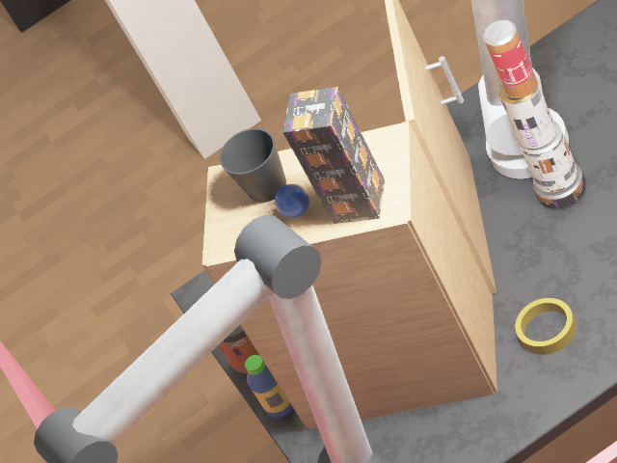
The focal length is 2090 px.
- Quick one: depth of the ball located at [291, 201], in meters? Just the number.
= 3.04
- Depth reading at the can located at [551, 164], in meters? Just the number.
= 3.43
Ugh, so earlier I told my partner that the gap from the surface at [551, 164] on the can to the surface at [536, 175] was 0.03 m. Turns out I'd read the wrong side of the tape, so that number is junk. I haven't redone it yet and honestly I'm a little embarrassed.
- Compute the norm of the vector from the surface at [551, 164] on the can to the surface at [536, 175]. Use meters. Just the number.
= 0.04
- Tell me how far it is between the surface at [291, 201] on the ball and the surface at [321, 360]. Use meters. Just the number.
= 0.24
